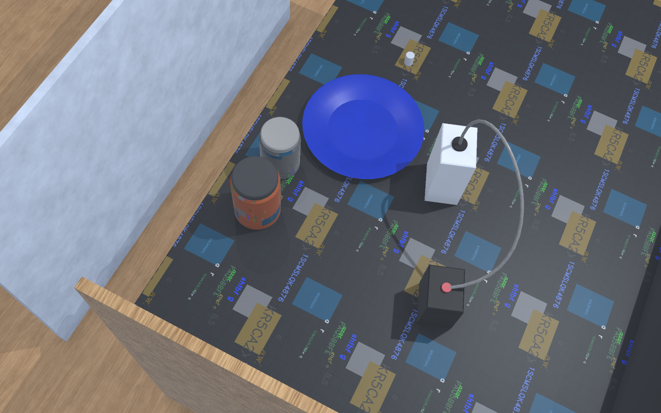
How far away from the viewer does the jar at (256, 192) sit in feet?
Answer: 4 ft.
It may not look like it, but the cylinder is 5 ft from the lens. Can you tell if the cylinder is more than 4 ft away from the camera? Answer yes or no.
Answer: Yes.
